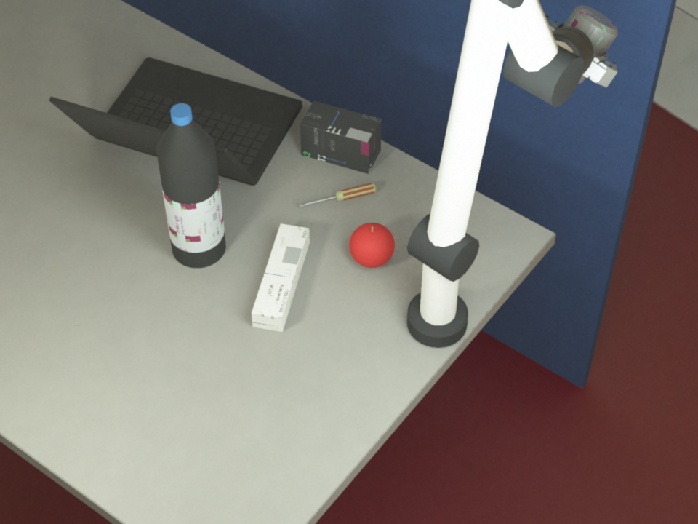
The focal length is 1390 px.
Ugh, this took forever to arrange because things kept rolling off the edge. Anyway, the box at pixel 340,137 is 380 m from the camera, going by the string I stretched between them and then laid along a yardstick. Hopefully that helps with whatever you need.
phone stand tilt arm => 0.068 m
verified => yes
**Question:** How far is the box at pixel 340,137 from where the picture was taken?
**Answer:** Roughly 2.32 m. The 380 m figure must have the wrong number or unit.

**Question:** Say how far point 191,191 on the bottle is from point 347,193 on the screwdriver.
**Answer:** About 0.32 m apart.

